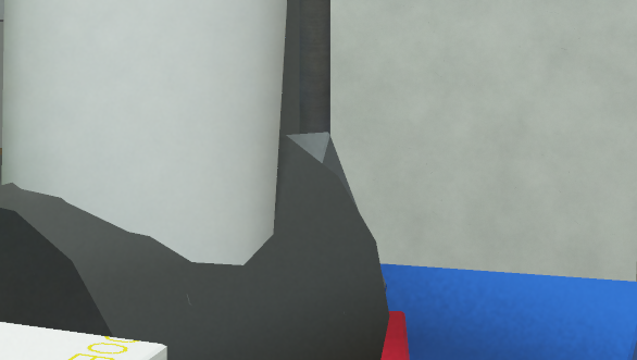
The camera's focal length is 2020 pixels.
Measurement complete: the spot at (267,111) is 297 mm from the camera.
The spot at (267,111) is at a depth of 297 mm.
